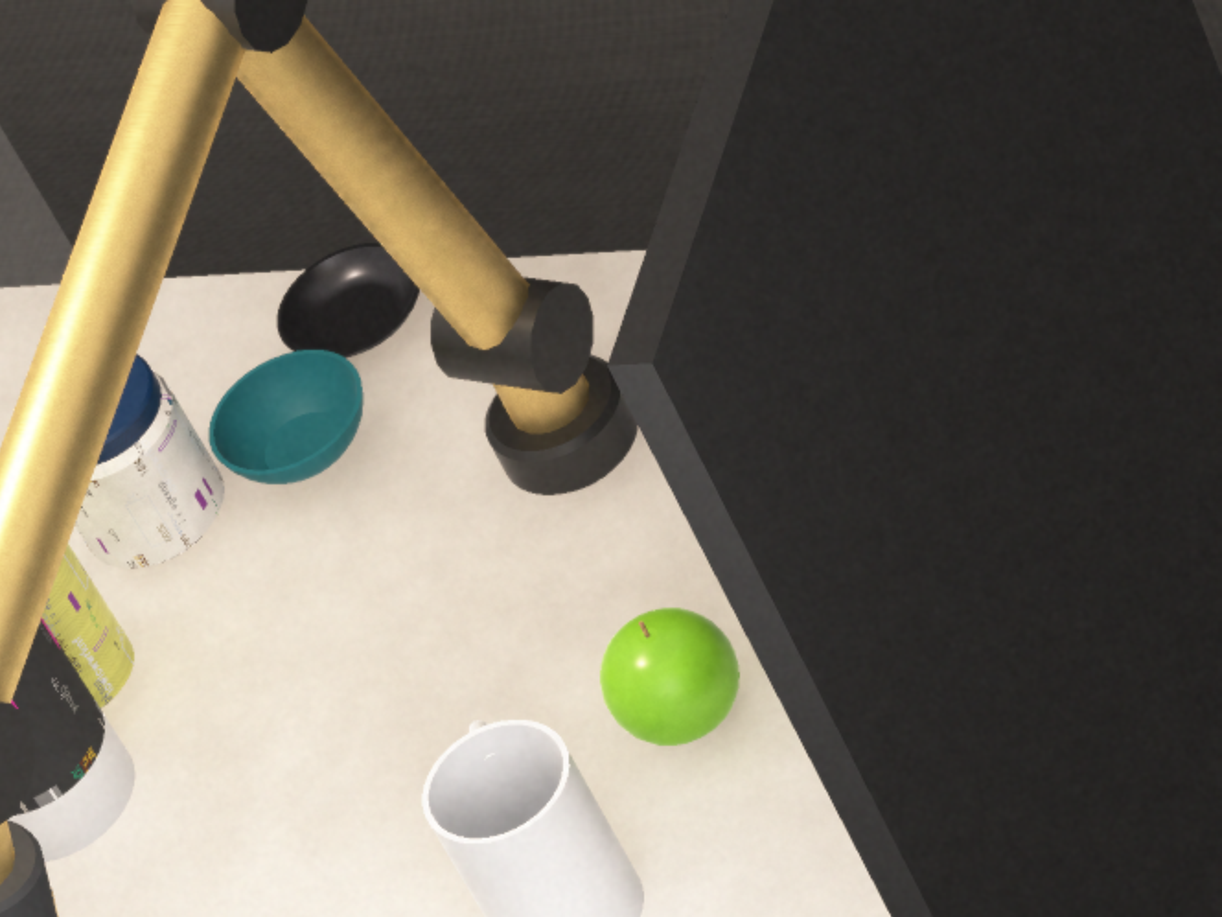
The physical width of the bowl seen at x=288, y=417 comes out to 0.09m.
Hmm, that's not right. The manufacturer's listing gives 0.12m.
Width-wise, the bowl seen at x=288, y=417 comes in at 0.12m.
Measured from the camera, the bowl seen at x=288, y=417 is 4.25m away.
